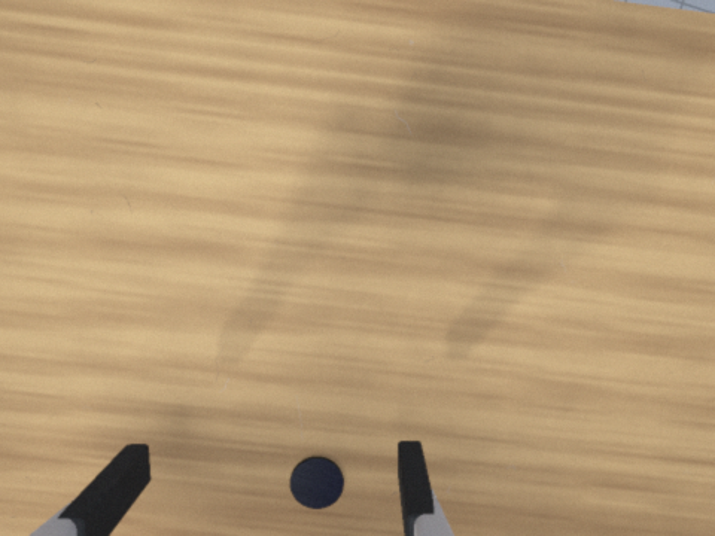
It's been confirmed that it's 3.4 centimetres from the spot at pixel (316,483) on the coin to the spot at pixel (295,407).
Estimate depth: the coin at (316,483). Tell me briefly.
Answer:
The depth of the coin at (316,483) is 24.4 centimetres.
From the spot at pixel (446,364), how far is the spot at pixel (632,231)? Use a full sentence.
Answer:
As the crow flies, the spot at pixel (446,364) to the spot at pixel (632,231) is 9.3 centimetres.
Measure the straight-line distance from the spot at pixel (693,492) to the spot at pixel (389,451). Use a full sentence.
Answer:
The distance from the spot at pixel (693,492) to the spot at pixel (389,451) is 13.4 centimetres.
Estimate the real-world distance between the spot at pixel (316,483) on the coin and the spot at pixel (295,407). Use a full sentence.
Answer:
From the spot at pixel (316,483) on the coin to the spot at pixel (295,407) it is 3.4 centimetres.
